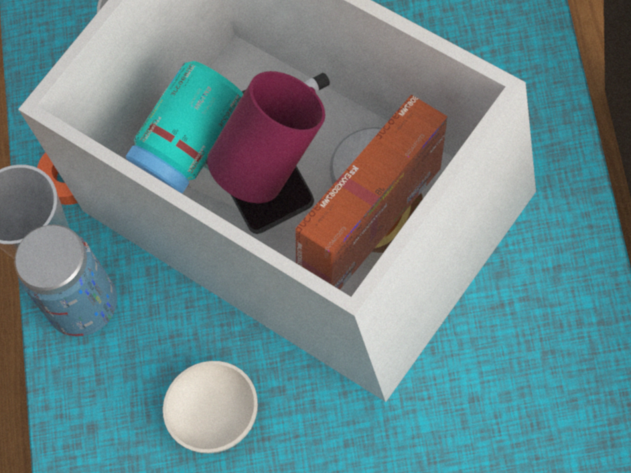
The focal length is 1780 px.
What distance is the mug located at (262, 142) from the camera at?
It's 1.59 metres away.
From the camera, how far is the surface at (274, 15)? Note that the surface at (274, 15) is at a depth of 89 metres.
I think there's been a mix-up: it looks like 1.75 metres, not 89 metres.
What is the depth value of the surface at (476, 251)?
I'd say 1.68 metres.
